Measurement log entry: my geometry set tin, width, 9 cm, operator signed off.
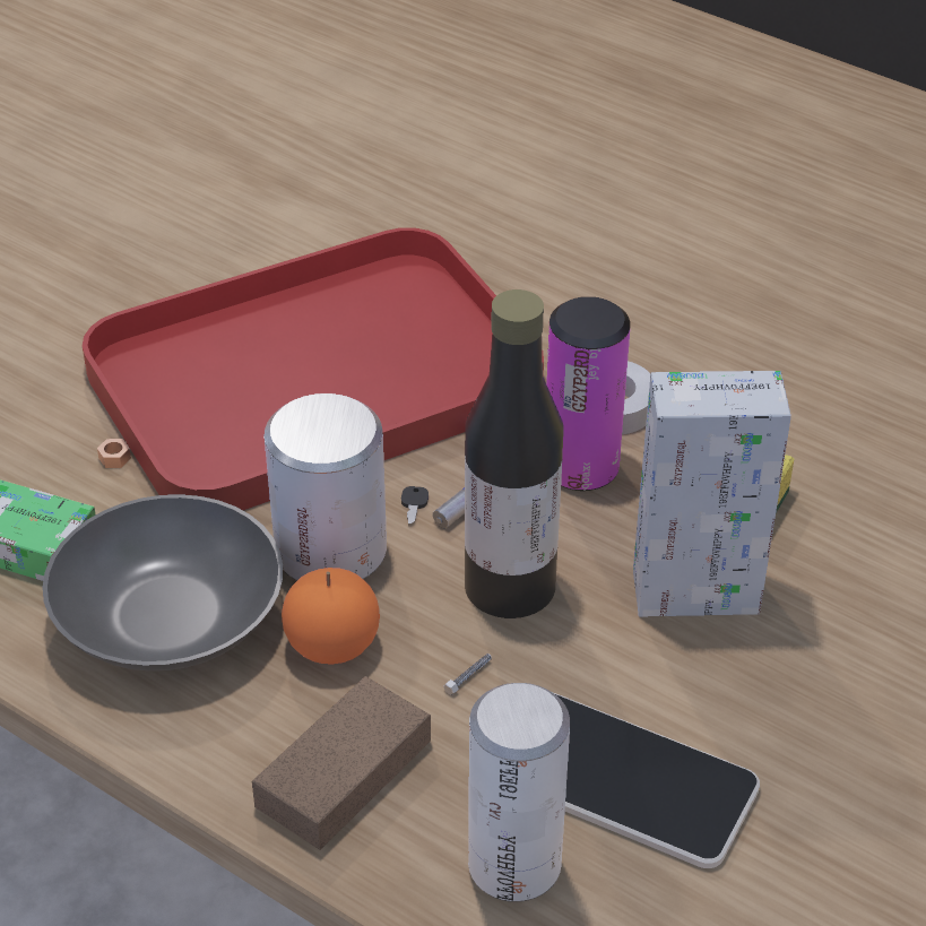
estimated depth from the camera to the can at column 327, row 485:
119 cm
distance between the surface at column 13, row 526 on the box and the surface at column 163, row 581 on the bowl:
10 cm
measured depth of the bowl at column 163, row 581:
126 cm
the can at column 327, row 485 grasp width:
7 cm
